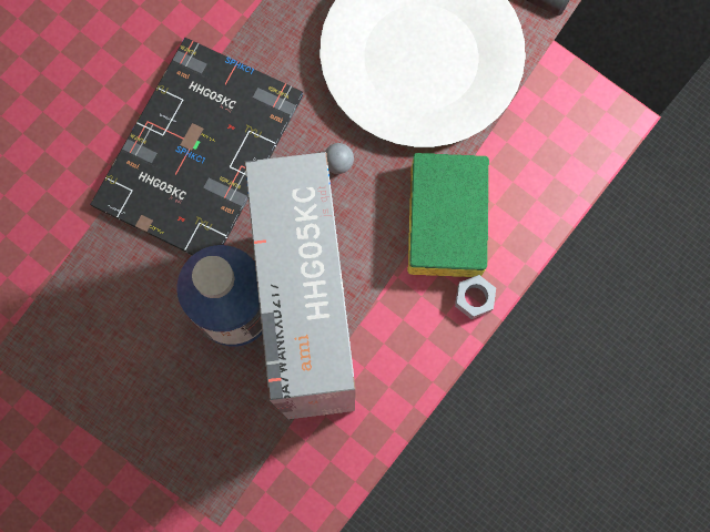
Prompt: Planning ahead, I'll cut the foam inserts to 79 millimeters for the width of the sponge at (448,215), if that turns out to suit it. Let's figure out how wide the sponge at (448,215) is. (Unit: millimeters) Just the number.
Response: 67

